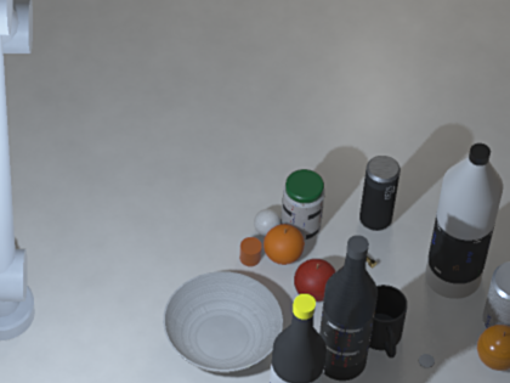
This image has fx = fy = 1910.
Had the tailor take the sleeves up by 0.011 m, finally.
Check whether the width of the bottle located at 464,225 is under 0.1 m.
Yes

